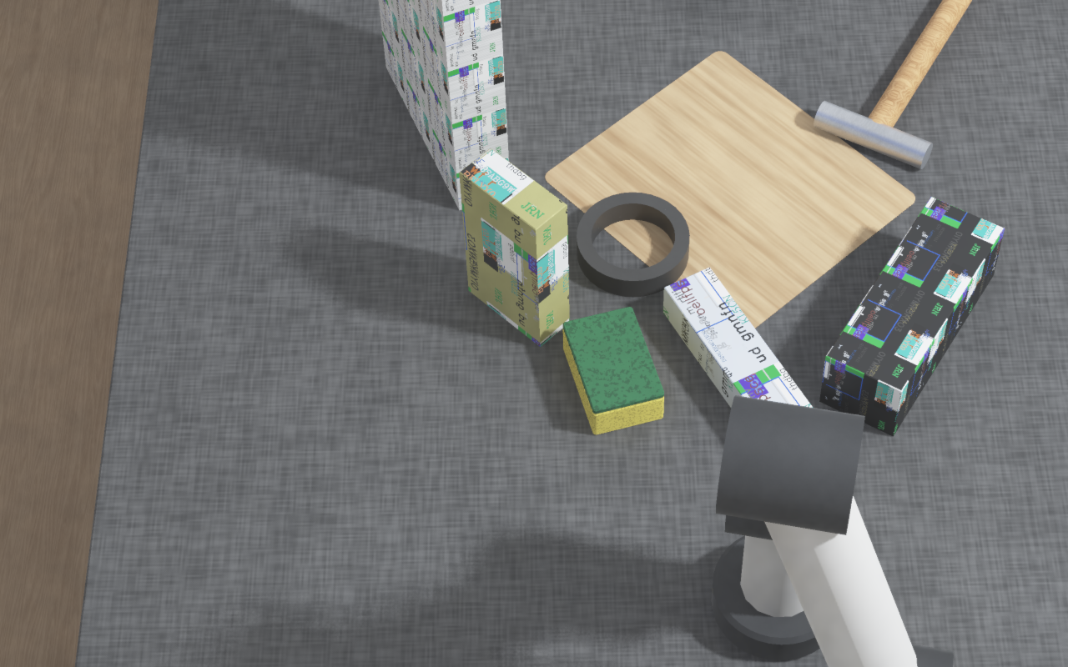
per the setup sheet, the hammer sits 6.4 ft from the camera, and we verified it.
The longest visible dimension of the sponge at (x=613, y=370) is 0.3 ft.
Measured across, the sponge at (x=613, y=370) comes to 0.2 ft.
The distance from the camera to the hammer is 6.4 ft.
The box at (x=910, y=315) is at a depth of 5.8 ft.
